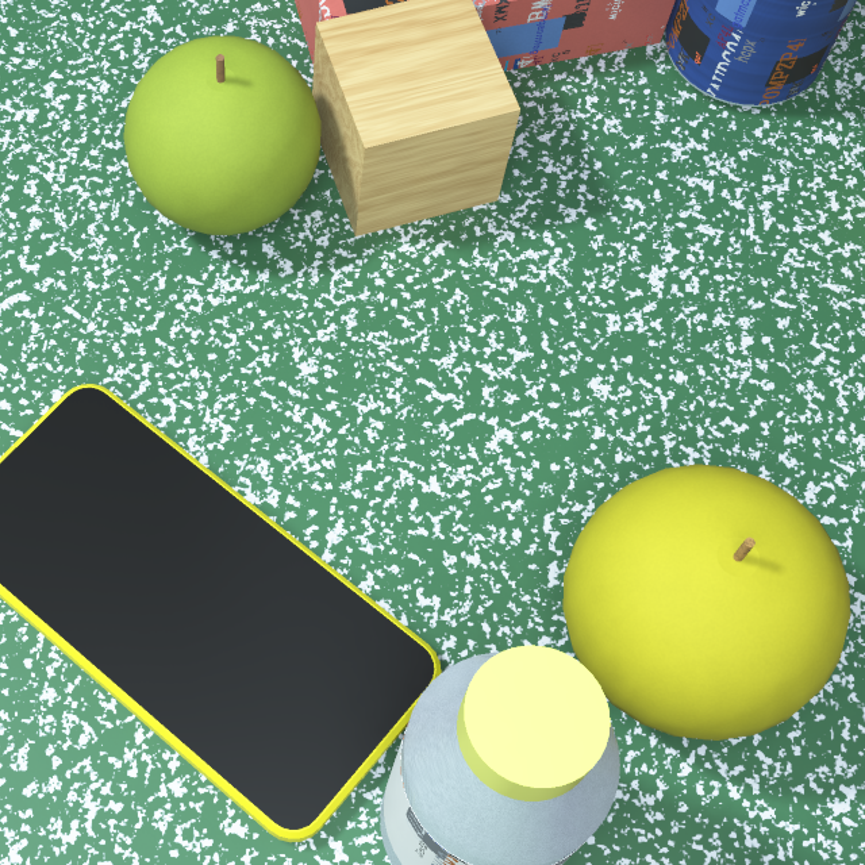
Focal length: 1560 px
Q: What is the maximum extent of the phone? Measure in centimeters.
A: roughly 14.1 centimeters
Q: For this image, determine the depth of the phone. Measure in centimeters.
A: roughly 44.3 centimeters
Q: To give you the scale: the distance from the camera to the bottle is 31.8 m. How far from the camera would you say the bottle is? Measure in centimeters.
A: Roughly 31.8 centimeters. The 31.8 m figure must have the wrong number or unit.
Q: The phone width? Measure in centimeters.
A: roughly 6.8 centimeters
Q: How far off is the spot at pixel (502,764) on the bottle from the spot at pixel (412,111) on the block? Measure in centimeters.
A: roughly 22 centimeters
